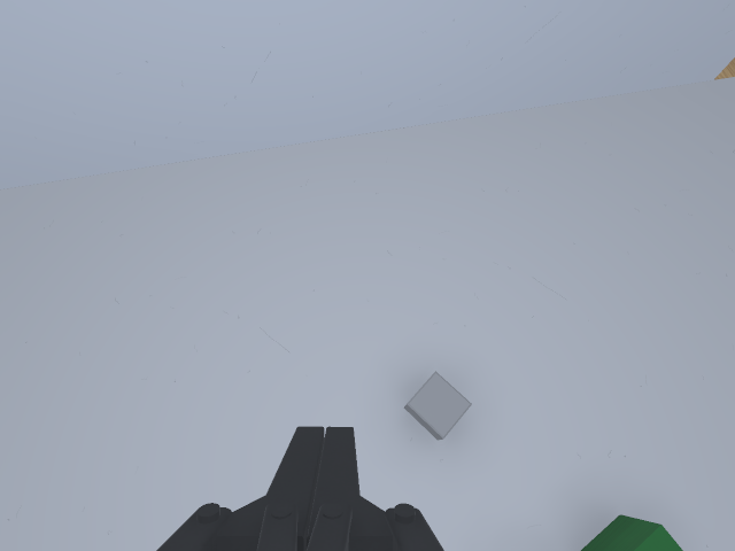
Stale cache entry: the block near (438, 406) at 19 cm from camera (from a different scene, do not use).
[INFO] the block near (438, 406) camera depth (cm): 26.2
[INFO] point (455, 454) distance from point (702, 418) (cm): 17.1
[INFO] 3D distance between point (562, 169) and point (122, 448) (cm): 40.1
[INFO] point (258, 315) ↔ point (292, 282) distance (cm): 3.5
